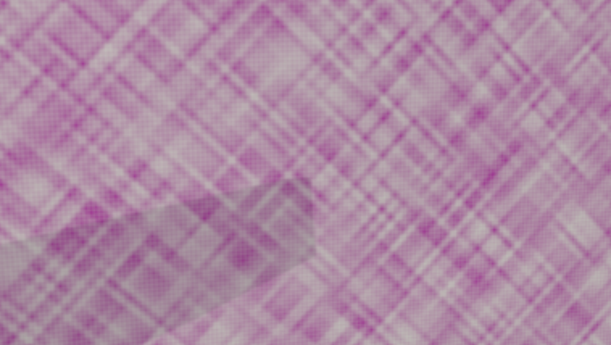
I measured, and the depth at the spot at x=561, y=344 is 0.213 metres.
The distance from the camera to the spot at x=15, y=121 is 0.179 metres.
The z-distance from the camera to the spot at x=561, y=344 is 0.213 metres.
